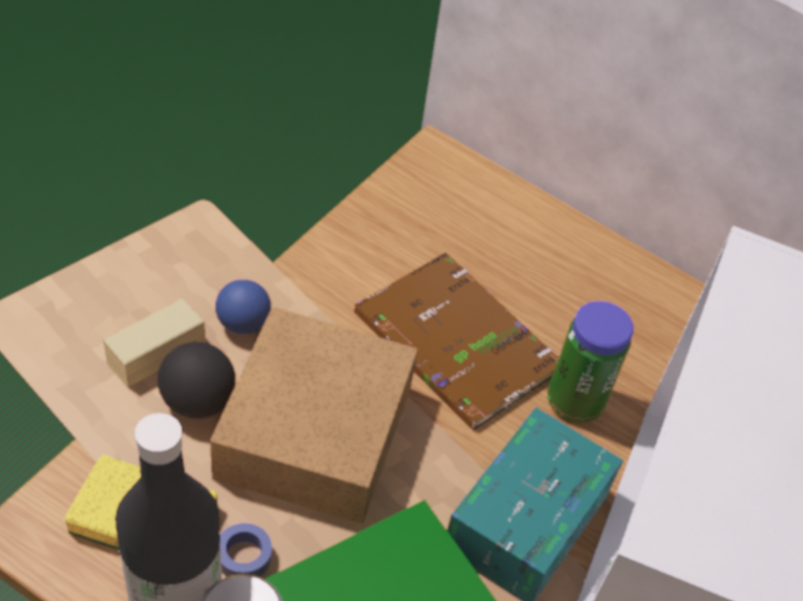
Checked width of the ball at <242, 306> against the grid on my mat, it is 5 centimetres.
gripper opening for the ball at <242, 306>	5 centimetres.
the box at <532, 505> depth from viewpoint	105 centimetres.
